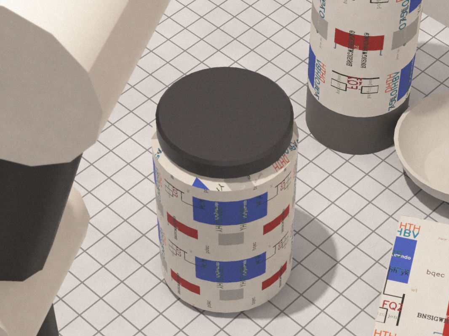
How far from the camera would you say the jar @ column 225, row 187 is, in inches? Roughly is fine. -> Roughly 29 inches.
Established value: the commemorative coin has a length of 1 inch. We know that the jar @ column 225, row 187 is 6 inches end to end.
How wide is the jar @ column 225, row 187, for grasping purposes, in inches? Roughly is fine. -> Roughly 3 inches.
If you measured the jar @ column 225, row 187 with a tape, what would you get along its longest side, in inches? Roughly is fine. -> 6 inches.
